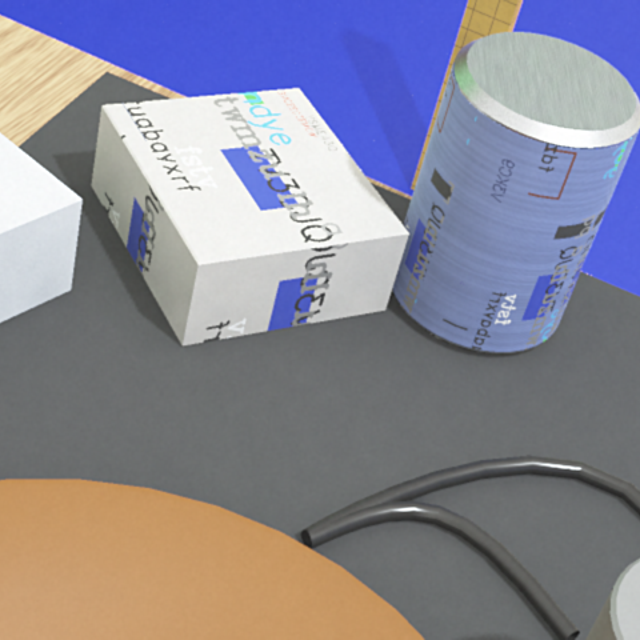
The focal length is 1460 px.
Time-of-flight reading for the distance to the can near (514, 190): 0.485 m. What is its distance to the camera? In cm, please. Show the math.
Depth = 48.5 cm (your figure)
There's nothing to calculate: the depth is 48.5 cm.
